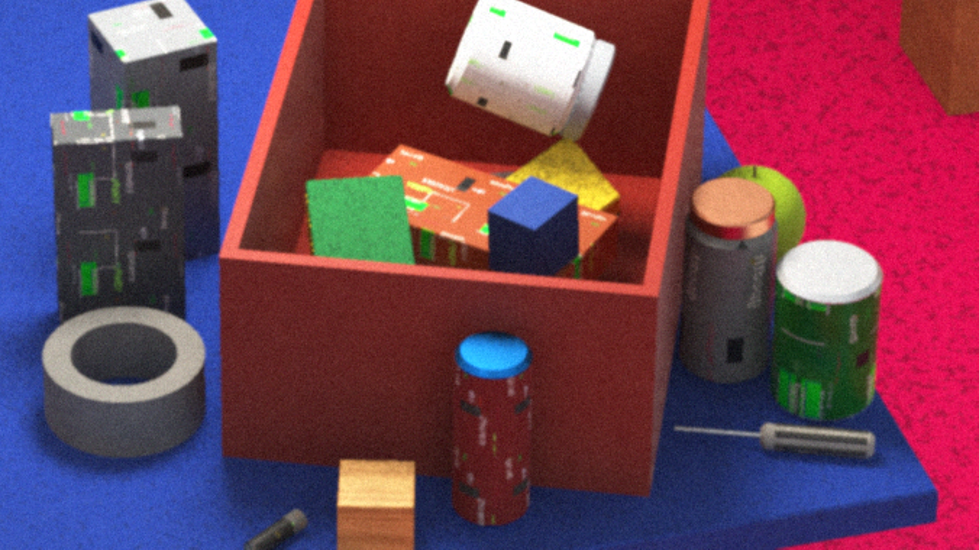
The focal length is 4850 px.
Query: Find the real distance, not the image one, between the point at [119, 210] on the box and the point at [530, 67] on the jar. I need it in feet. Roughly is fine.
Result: around 1 foot
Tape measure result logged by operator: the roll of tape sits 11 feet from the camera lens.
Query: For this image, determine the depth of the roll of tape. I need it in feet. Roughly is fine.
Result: 11 feet
